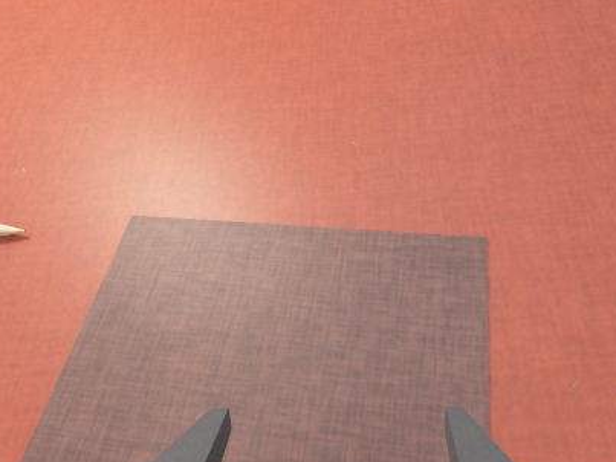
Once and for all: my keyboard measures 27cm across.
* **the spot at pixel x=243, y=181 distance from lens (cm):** 37
